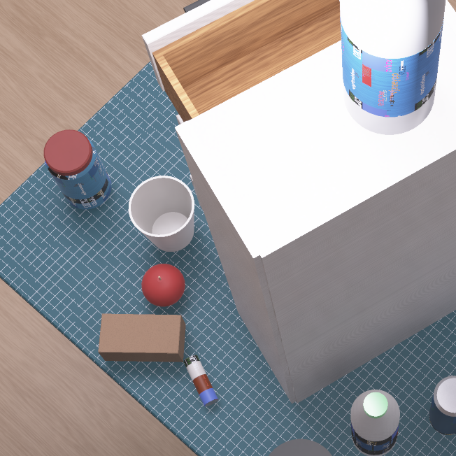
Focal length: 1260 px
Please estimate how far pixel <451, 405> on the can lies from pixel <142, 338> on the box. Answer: ~1.4 ft
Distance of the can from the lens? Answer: ~5.2 ft
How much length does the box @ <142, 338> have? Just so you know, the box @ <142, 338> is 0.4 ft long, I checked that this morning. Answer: 0.4 ft
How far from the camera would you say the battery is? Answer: ~6 ft
